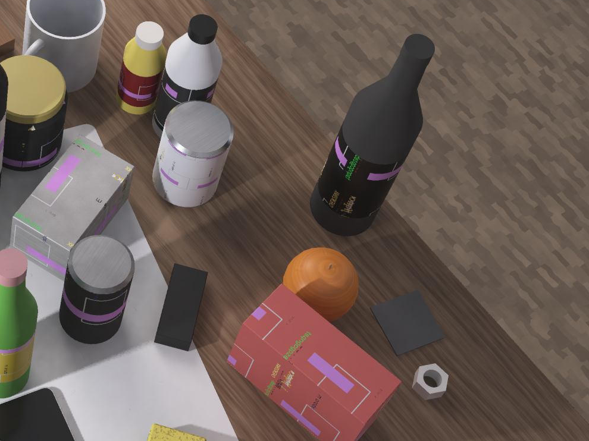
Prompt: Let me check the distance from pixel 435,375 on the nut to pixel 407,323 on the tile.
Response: ~7 cm.

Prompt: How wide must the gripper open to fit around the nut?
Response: ~4 cm.

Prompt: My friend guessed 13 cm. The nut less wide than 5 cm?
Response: Yep.

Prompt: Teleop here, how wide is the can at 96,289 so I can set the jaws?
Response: ~6 cm.

